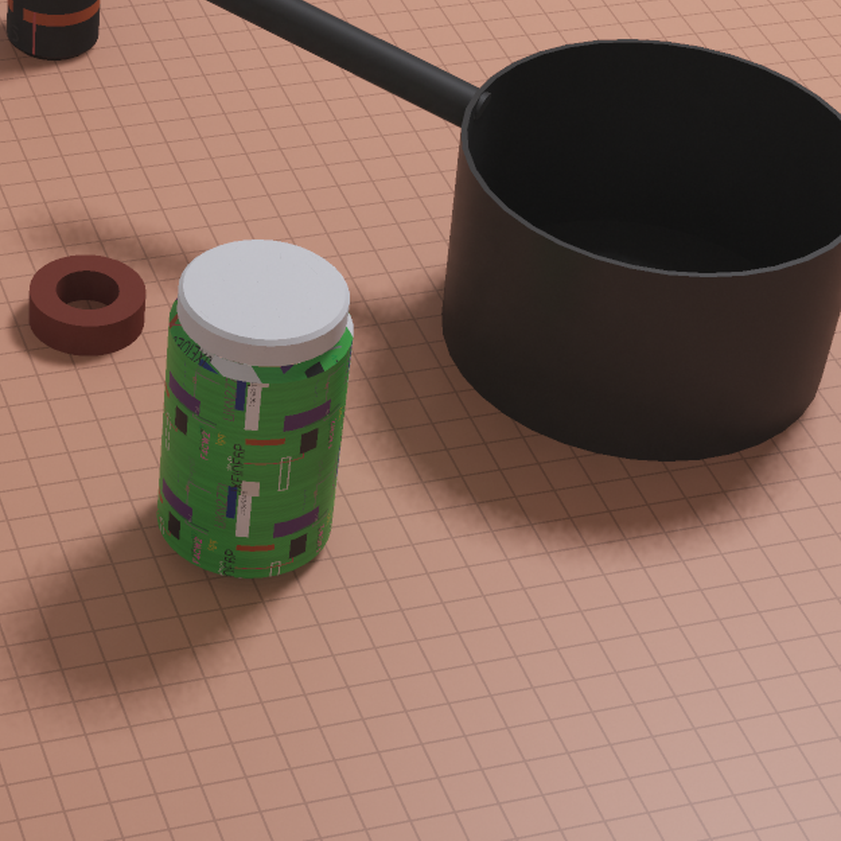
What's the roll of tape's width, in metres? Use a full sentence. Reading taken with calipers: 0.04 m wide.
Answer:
The true width of the roll of tape is 0.04 m.
